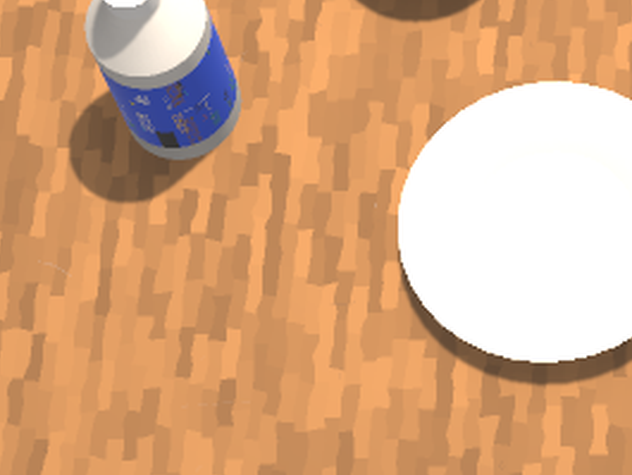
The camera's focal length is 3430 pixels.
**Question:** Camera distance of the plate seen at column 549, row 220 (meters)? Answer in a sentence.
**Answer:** The camera is separated from the plate seen at column 549, row 220 by 1.78 meters.

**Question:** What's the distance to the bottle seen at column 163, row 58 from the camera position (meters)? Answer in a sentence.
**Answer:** The bottle seen at column 163, row 58 sits 1.74 meters from the camera.

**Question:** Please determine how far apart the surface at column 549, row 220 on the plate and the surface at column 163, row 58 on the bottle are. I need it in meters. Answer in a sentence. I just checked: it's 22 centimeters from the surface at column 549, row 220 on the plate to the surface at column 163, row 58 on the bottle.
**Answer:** The surface at column 549, row 220 on the plate and the surface at column 163, row 58 on the bottle are 0.22 meters apart.

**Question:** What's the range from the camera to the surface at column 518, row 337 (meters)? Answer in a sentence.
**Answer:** Seen from the camera, the surface at column 518, row 337 lies at a depth of 1.75 meters.

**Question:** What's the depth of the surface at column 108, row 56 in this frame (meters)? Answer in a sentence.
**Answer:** The depth of the surface at column 108, row 56 is 1.75 meters.

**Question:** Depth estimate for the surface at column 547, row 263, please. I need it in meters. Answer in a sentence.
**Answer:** The distance from the camera to the surface at column 547, row 263 is 1.78 meters.

